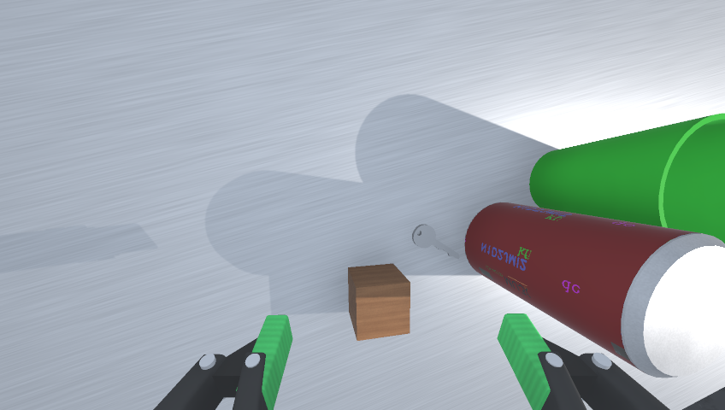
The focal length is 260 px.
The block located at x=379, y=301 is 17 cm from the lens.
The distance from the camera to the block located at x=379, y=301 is 17 cm.
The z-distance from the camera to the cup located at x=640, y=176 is 14 cm.
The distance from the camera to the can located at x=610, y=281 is 11 cm.
